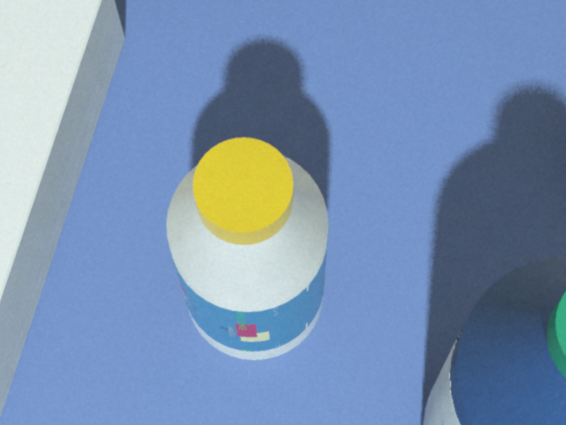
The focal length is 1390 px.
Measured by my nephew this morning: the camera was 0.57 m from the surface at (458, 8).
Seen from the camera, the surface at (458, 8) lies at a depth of 0.57 m.
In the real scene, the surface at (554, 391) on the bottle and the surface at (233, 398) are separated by 0.18 m, point to point.
